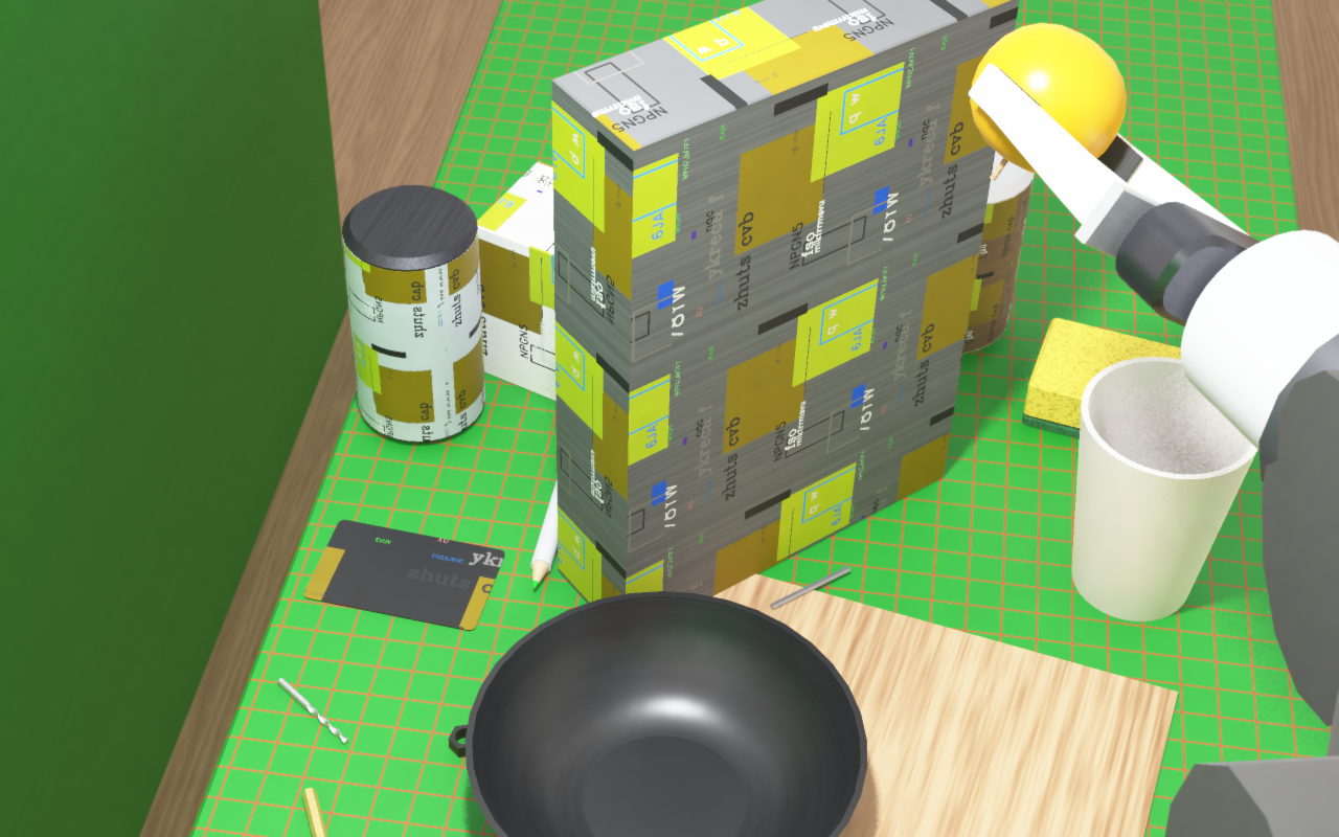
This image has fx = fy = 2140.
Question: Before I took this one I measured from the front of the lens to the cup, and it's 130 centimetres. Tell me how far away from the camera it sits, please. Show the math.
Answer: Distance from the camera = 130.0 cm (as stated)
So the depth is 130.0 cm.
